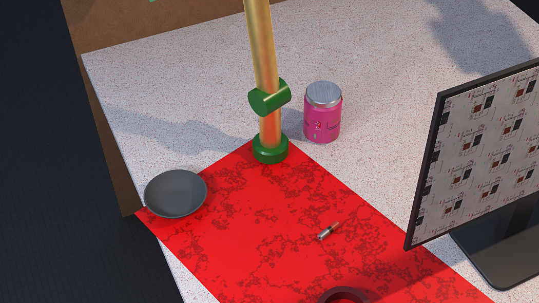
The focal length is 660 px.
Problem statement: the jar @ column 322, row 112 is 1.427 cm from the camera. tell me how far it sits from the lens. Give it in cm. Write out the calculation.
1.427 cm can't be right, so I'll go by the picture.
Physical size ≈ 13.7 cm
Endpoints: (321, 143), (323, 80)
Size in the image = √((323 - 321)² + (143 - 80)²) = 63 px
Distance = focal length × physical size / size in the image = 660 × 13.7 / 63 = 143.5 cm
